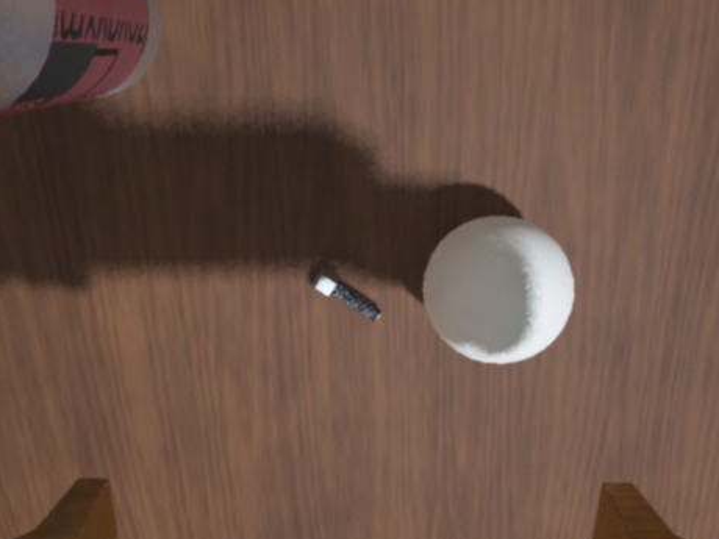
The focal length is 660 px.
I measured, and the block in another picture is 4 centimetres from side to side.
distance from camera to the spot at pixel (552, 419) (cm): 23
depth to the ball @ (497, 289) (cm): 17
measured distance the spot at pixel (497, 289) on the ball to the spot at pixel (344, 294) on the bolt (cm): 5
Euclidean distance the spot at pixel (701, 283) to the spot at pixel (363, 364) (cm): 12
